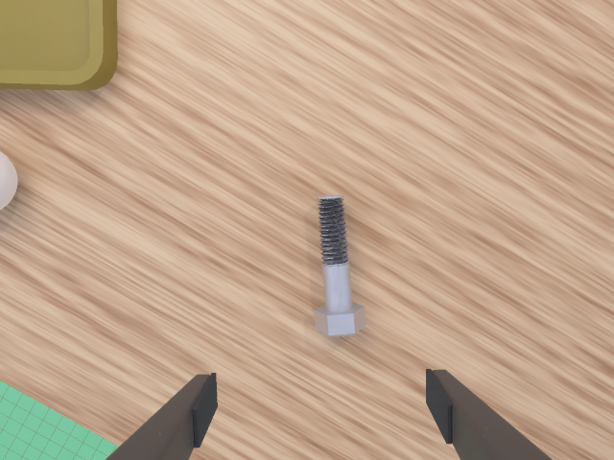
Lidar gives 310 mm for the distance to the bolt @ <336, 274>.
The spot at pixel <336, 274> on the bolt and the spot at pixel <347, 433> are 122 mm apart.
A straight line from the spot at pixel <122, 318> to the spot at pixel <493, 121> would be 284 mm long.
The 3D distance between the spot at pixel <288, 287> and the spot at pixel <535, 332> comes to 173 mm.
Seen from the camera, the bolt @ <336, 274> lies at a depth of 310 mm.
